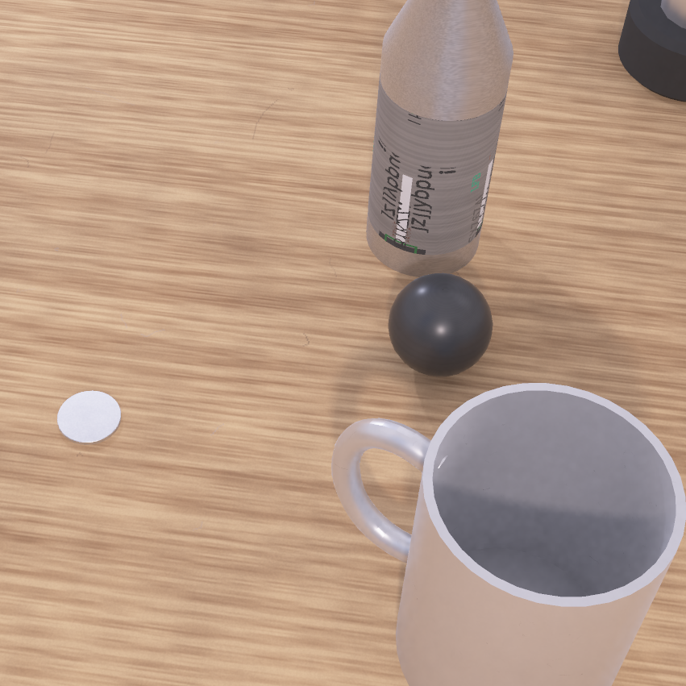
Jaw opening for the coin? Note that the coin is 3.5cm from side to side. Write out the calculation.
Physical span = 3.5 cm (from the question)
So the width is 3.5 cm.
